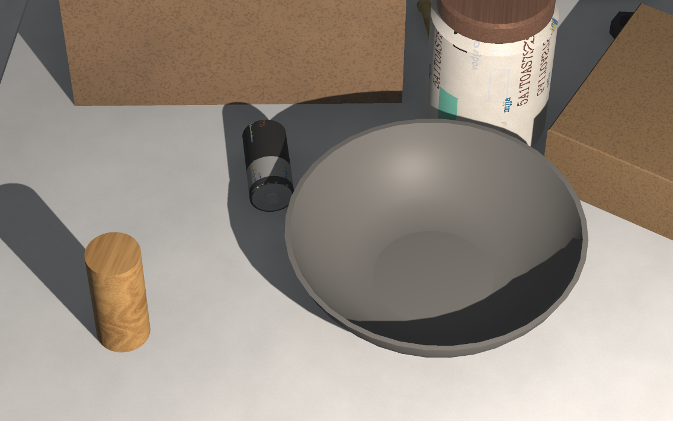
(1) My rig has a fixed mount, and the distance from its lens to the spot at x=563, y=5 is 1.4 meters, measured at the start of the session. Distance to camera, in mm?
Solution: 1400 millimeters
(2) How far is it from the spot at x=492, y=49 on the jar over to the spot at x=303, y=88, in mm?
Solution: about 169 millimeters
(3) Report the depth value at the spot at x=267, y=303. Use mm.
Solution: about 1212 millimeters
